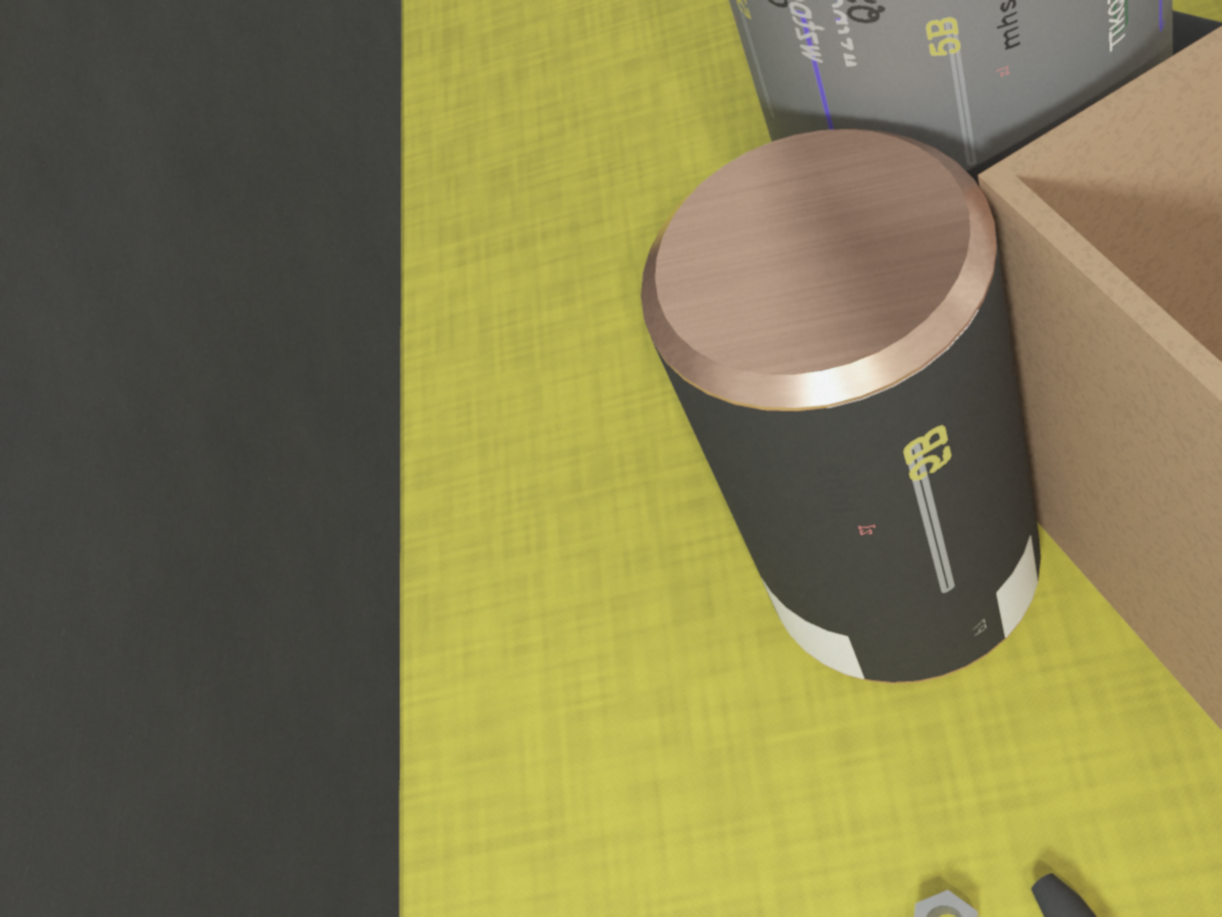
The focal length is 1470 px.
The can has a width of 0.063 m.
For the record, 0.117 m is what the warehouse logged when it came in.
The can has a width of 0.117 m.
